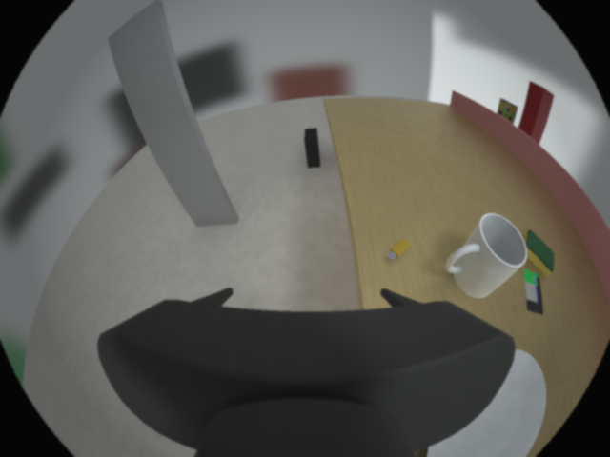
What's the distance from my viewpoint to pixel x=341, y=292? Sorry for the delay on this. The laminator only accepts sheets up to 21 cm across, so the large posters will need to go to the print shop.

92.6 cm.

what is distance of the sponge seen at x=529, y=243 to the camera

21.2 cm.

